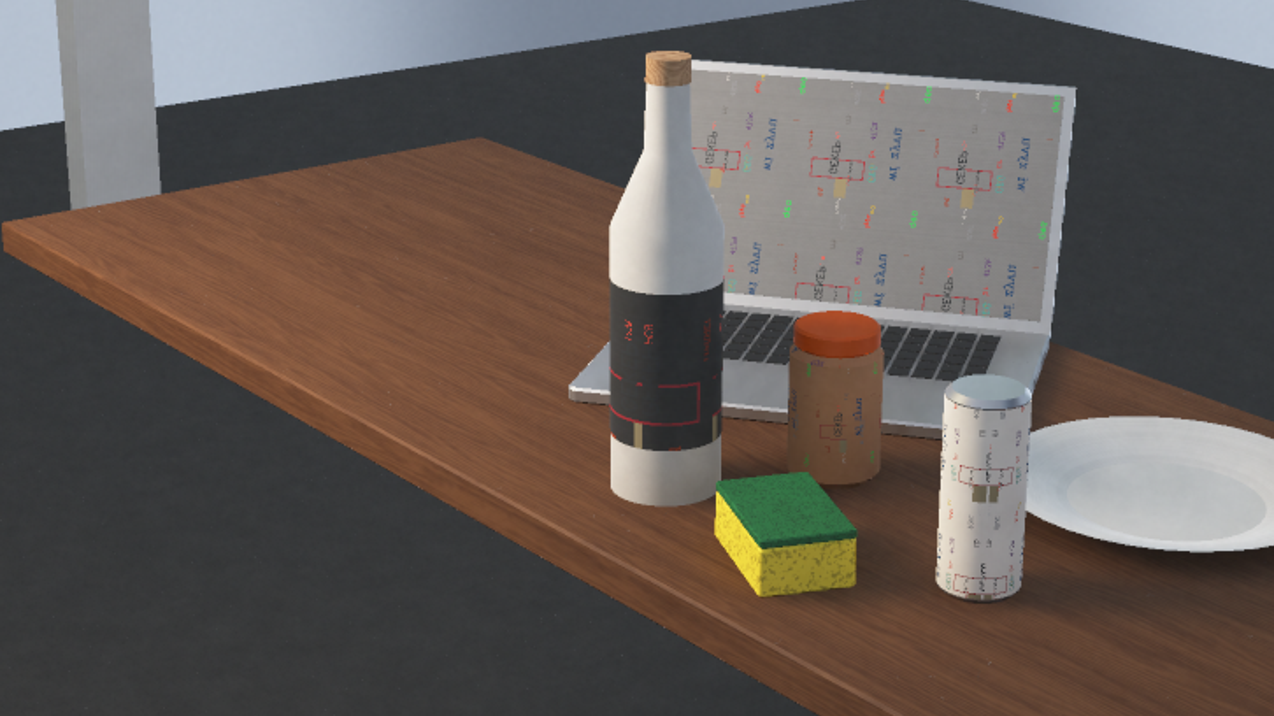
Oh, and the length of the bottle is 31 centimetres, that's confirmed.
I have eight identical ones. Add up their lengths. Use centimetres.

248 centimetres

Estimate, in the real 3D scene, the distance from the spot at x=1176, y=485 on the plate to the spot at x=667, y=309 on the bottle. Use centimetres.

about 38 centimetres

